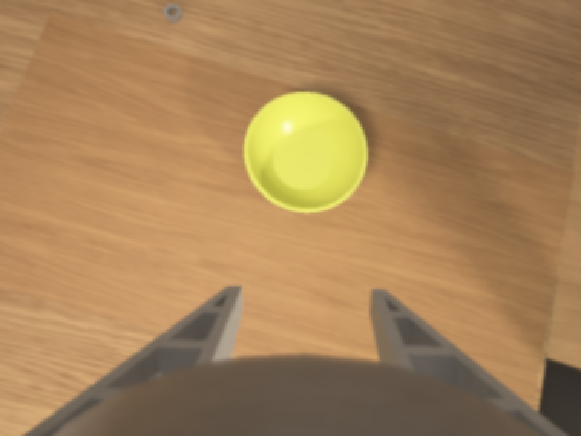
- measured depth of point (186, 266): 42.9 cm.
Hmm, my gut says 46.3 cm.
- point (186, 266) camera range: 42.9 cm.
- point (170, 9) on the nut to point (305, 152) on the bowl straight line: 20.7 cm.
